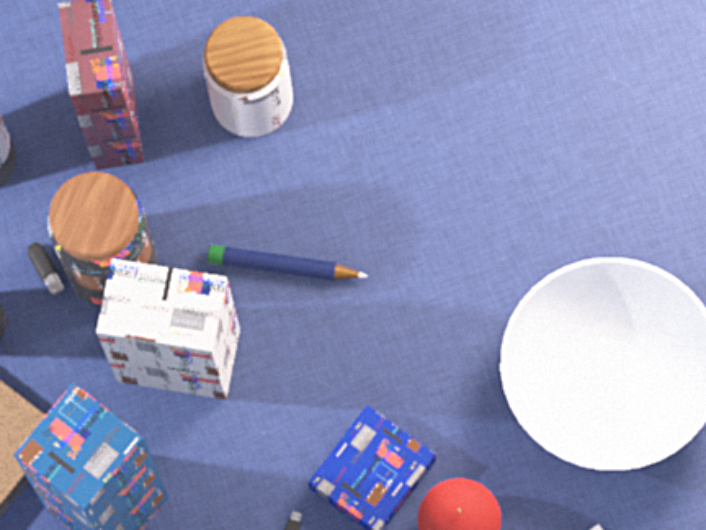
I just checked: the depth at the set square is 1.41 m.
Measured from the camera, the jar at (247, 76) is 2.49 m away.
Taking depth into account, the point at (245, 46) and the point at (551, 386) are 0.37 m apart.
